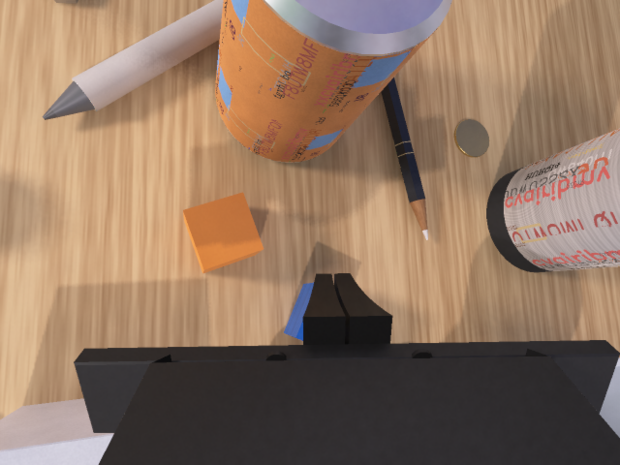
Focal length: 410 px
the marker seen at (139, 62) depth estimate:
193 millimeters
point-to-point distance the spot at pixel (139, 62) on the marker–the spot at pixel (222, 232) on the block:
92 millimeters
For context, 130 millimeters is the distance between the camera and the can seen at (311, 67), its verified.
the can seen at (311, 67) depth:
130 millimeters
